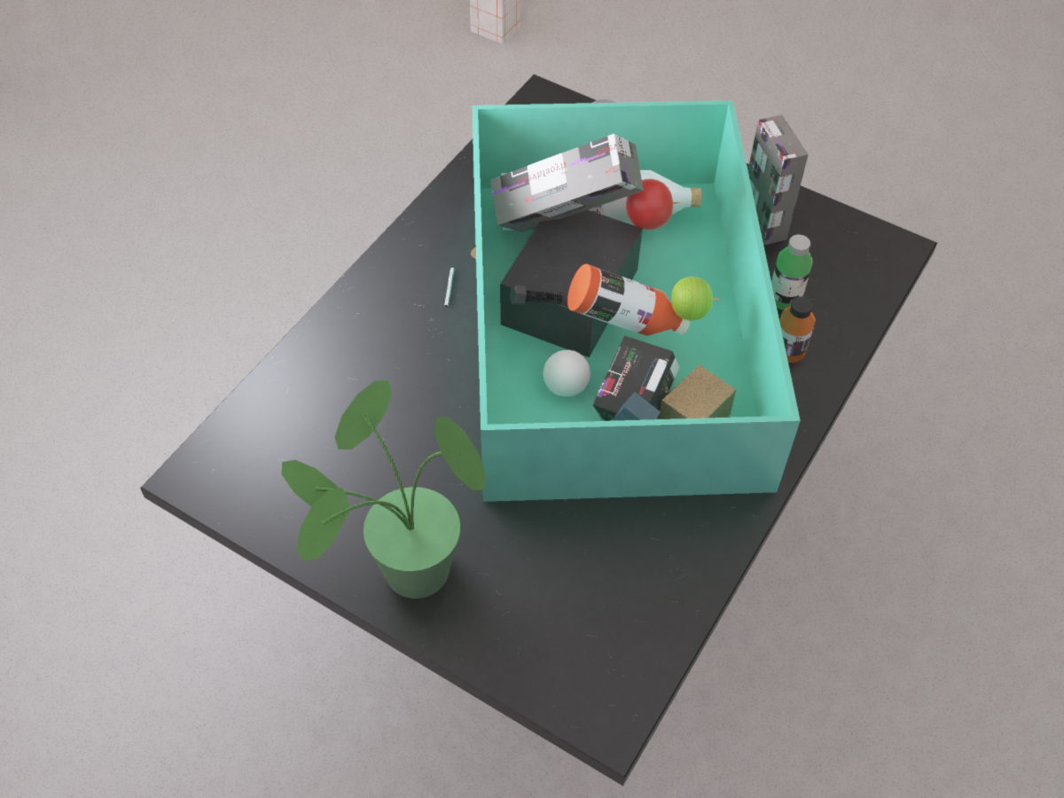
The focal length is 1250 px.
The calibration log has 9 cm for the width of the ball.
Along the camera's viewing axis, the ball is 243 cm out.
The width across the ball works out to 9 cm.
